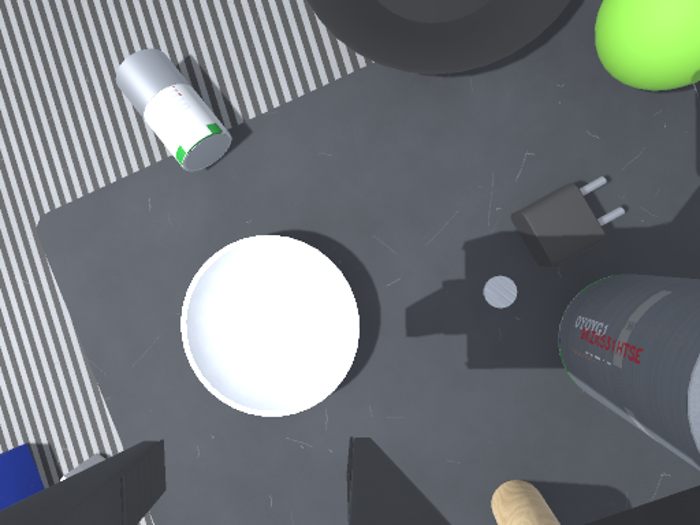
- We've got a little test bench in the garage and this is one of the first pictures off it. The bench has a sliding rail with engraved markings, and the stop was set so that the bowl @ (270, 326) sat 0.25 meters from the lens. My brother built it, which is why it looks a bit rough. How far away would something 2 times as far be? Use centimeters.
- 50 cm.
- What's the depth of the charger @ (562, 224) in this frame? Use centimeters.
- 21.5 cm.
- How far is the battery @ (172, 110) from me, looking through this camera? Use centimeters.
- 22.3 cm.
